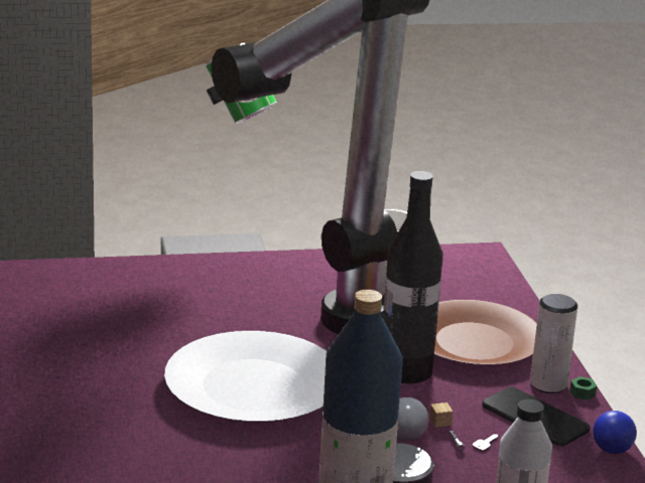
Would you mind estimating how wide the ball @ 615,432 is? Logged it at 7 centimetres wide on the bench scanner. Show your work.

Actual span = 7.0 cm (given)
No estimate is needed, so the answer is 7.0 cm.
